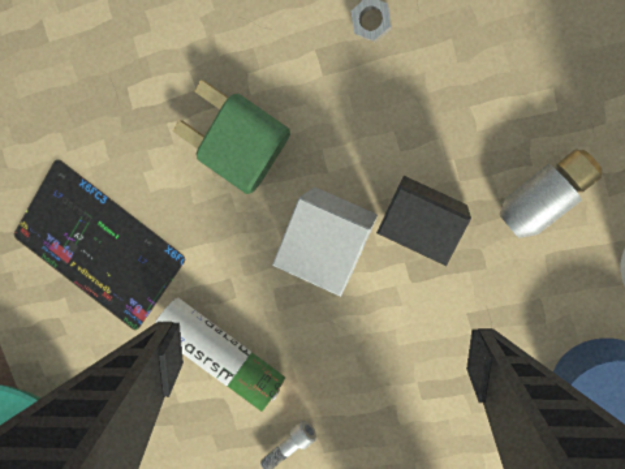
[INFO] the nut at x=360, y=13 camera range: 24 cm
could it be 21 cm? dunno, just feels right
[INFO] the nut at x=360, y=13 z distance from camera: 24 cm
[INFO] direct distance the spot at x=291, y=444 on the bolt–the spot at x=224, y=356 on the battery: 6 cm
